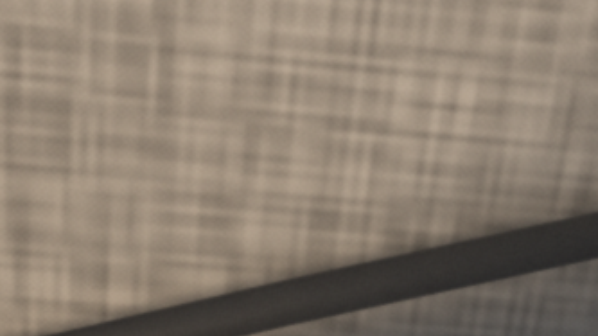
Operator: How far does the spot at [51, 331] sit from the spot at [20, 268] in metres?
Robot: Around 0.009 metres, point to point.
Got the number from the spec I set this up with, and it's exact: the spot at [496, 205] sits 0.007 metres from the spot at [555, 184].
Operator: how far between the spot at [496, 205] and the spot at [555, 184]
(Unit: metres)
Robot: 0.007 metres
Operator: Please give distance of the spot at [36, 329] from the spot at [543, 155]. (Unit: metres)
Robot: It comes to 0.06 metres.
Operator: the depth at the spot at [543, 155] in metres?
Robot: It's 0.116 metres away.
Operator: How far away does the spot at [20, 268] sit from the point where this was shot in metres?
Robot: That's 0.123 metres.
